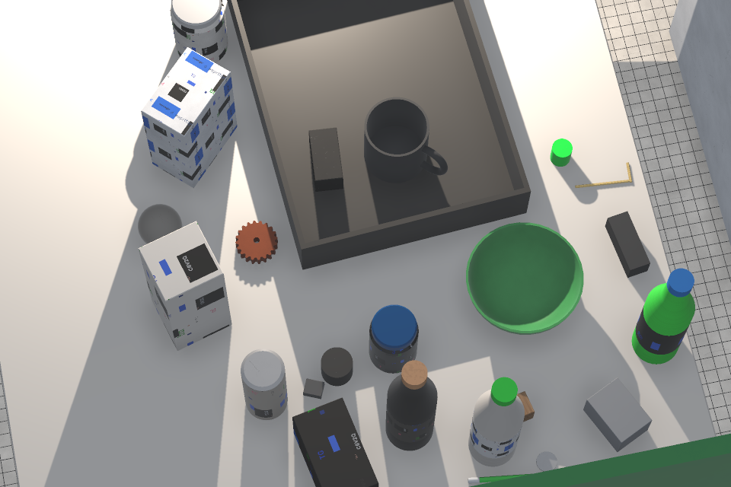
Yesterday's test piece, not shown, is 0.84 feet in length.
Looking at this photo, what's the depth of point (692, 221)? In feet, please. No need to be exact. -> 12
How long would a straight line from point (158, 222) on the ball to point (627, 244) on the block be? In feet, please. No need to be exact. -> 2
